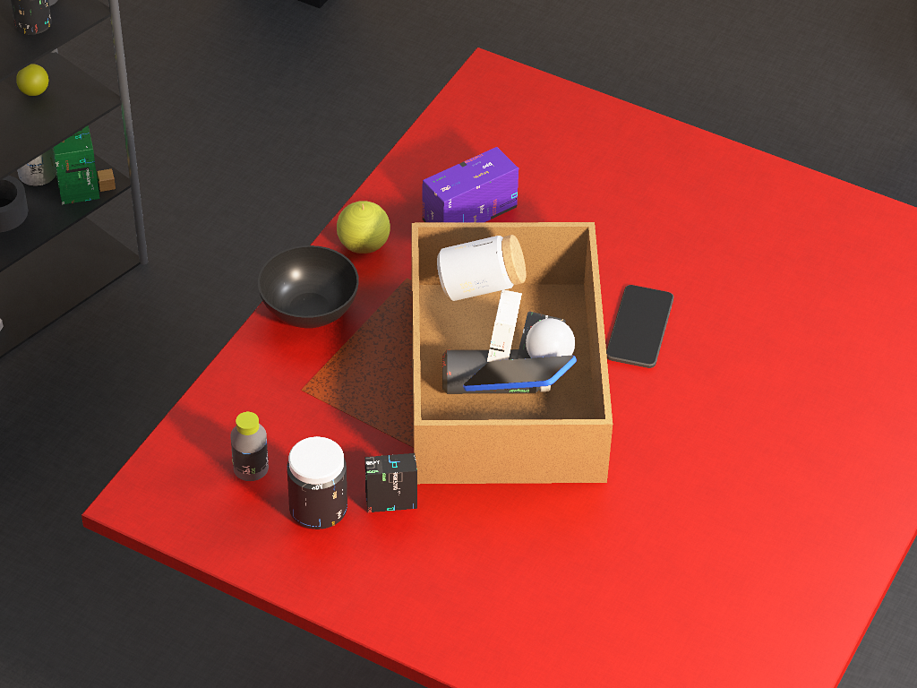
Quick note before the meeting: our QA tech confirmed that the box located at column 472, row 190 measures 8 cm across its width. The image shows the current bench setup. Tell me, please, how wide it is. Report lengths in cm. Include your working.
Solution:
Real size = 8.0 cm (given)
There's nothing to calculate: the width is 8.0 cm.
